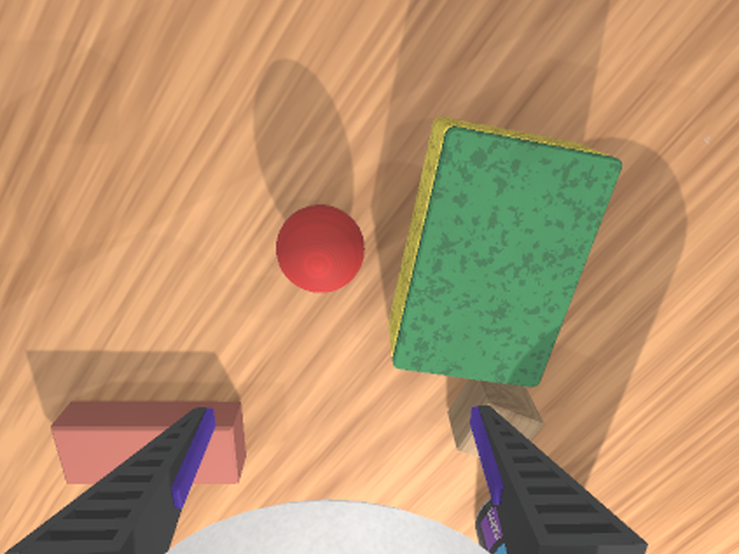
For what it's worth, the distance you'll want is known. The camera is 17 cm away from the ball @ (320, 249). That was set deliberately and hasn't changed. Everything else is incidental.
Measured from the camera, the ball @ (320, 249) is 17 cm away.
